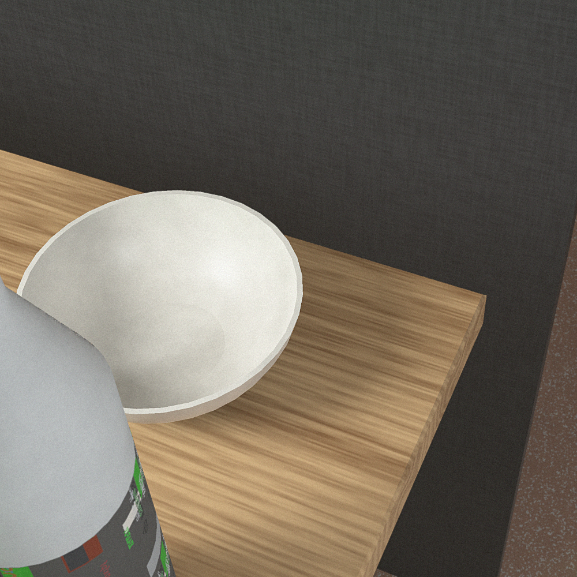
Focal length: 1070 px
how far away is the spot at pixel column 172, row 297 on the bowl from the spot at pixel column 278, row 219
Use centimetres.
About 42cm
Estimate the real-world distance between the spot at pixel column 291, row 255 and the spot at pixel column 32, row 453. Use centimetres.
About 27.1cm
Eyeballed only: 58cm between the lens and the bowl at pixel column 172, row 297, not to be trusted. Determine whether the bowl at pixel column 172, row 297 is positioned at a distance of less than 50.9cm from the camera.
Nope
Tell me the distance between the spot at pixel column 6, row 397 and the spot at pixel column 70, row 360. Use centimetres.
About 2.7cm
